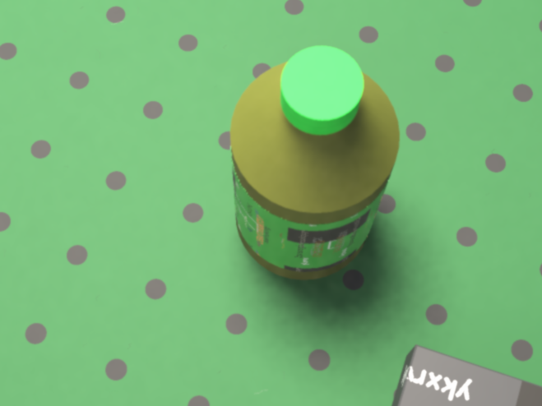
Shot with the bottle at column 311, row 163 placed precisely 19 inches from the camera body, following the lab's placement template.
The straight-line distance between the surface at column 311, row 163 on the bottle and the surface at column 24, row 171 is 10.4 inches.
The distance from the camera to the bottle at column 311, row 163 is 19 inches.
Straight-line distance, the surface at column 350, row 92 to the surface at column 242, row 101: 3.3 inches.
